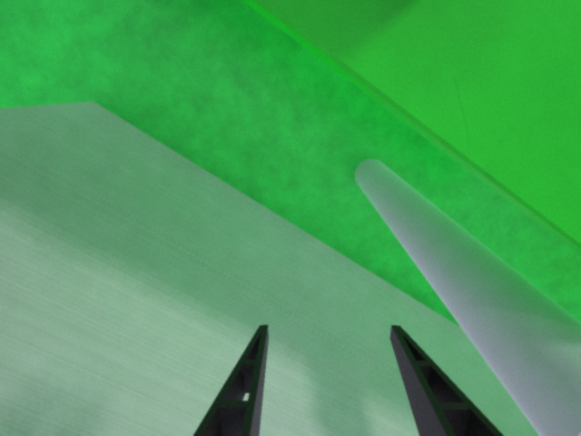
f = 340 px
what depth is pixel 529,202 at It's 185 millimeters away.
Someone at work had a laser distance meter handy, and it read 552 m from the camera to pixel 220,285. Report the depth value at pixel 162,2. 810 millimeters from the camera.
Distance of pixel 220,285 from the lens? About 552 millimeters, going by the photo. Is 552 m a typo?
